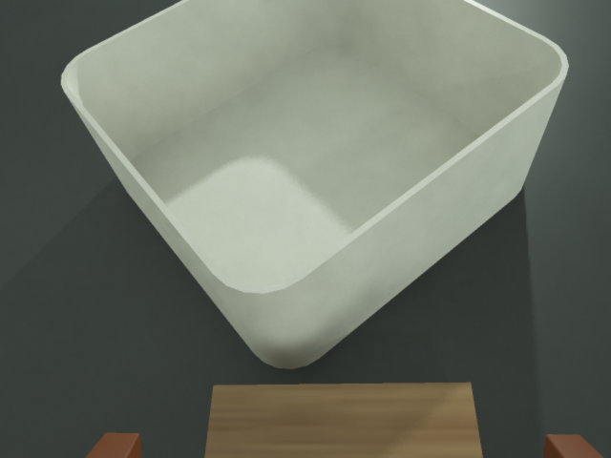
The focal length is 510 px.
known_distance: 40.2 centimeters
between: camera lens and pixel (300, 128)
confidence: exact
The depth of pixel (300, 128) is 40.2 centimeters.
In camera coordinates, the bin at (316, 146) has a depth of 39 centimeters.
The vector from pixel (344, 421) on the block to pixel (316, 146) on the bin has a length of 21.4 centimeters.
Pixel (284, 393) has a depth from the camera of 24.9 centimeters.
